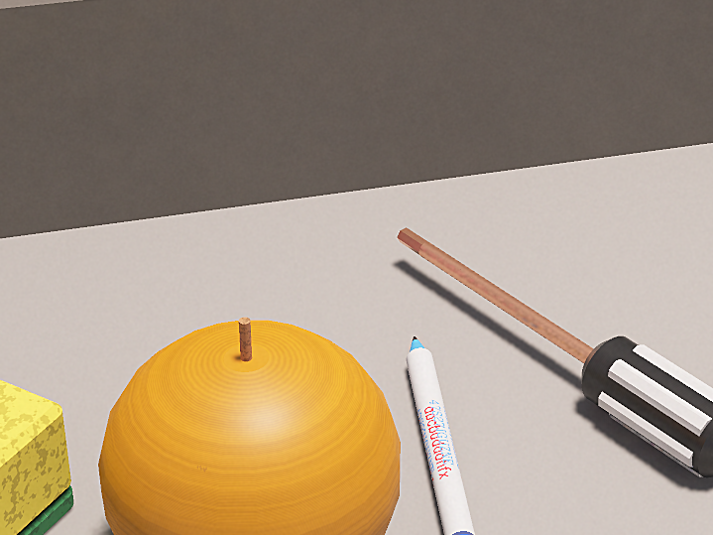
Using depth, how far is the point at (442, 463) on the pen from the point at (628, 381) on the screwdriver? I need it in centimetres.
Looks like 5.2 centimeters.

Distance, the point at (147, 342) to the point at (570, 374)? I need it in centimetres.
It comes to 11.7 centimeters.

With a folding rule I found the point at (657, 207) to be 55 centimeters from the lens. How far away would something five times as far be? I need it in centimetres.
Going by the figure you gave, it's 275 centimeters.

